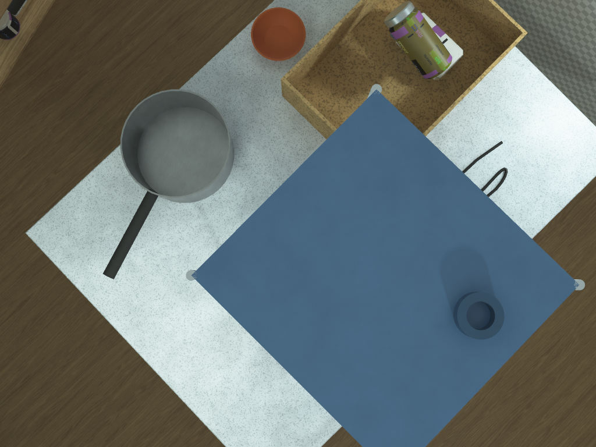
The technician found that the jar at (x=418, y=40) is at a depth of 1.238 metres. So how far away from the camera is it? 1.238 metres
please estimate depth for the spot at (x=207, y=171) 1.368 metres
